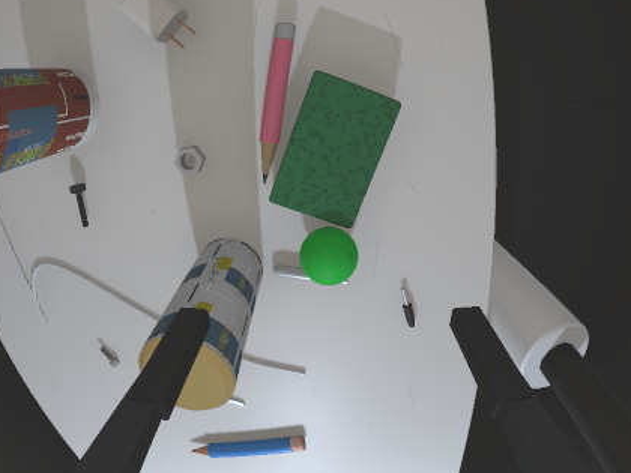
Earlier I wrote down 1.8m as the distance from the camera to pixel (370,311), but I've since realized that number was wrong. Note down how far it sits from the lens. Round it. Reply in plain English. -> Its depth is about 0.32m.
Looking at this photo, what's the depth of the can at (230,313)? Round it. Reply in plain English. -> Close to 0.2m.
